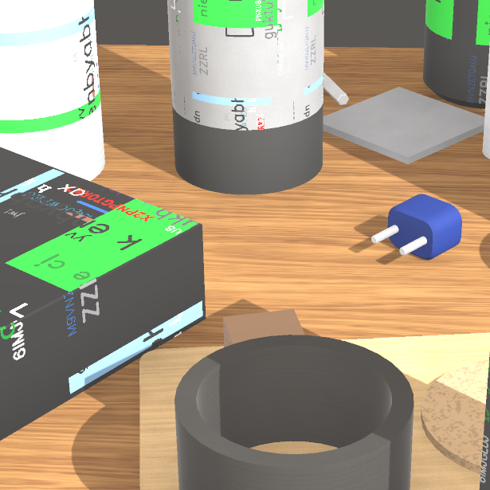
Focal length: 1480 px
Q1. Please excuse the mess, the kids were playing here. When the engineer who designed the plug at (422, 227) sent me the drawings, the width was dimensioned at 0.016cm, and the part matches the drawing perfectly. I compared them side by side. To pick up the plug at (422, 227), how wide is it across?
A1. About 4cm, going by the photo. Is 0.016cm a typo?

